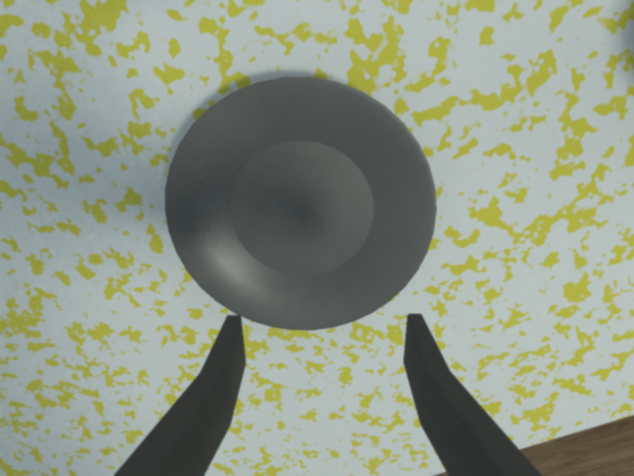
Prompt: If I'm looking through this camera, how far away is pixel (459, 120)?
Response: ~0.223 m.

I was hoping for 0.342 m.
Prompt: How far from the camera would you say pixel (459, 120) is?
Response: ~0.223 m.

